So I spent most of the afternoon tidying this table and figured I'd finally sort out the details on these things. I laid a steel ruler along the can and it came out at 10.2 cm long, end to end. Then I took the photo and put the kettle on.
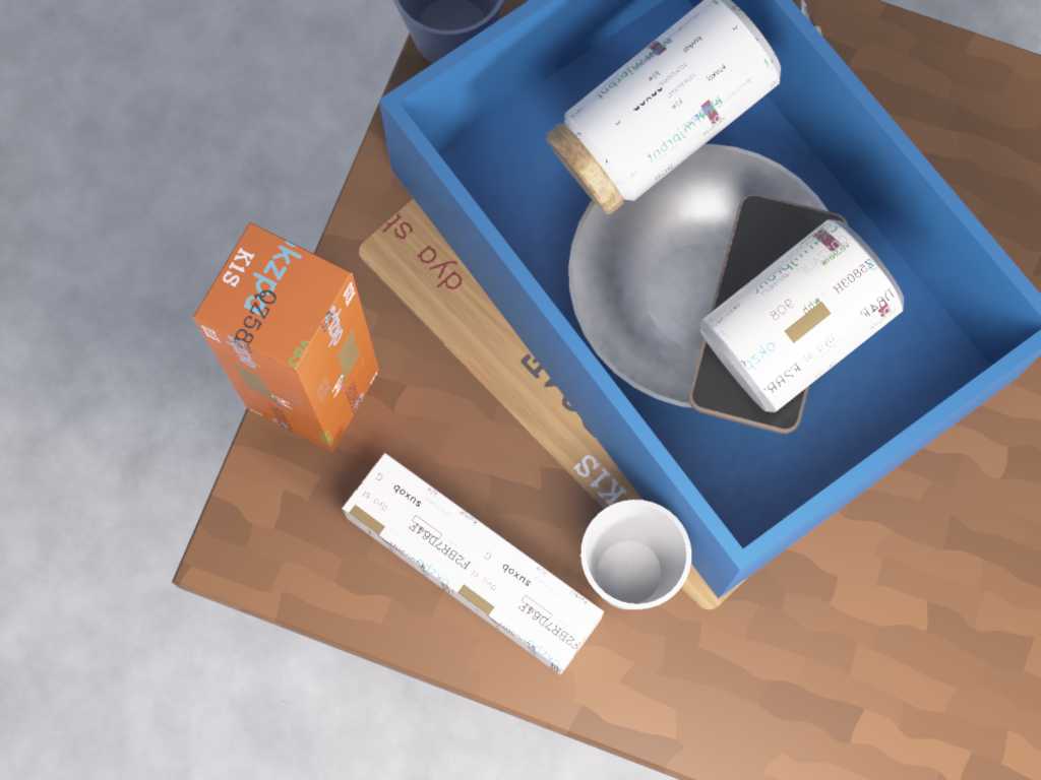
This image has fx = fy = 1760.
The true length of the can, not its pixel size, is 10.2 cm.
